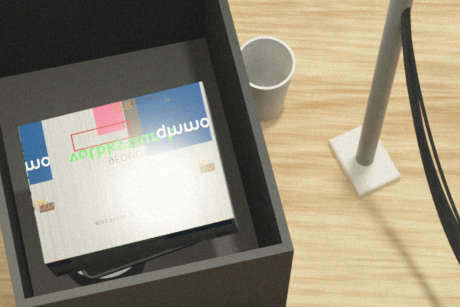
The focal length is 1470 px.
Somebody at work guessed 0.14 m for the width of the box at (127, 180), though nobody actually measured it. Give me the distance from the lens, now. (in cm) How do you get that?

Actual size ≈ 21.5 cm
Opposite edges: (33, 202), (220, 156)
Size in the image = √((220 - 33)² + (202 - 156)²) = 193 px
Distance from the camera = focal length · actual size / size in the image = 1470 · 21.5 / 193 = 163.8 cm
